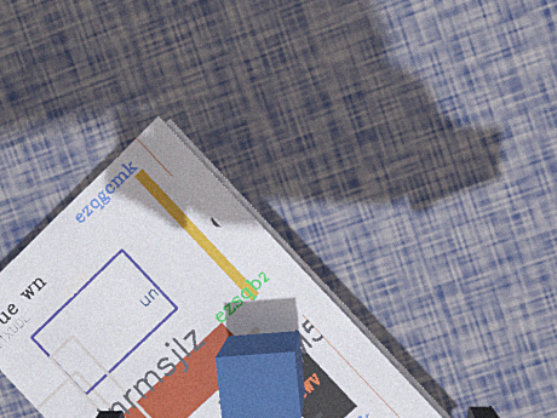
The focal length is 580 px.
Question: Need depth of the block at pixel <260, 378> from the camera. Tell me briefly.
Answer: Approximately 8 inches.

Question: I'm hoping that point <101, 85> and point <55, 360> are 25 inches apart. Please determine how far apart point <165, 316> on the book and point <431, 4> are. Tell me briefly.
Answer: Approximately 6 inches.

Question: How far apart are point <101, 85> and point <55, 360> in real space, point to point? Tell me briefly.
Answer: Looks like 4 inches.

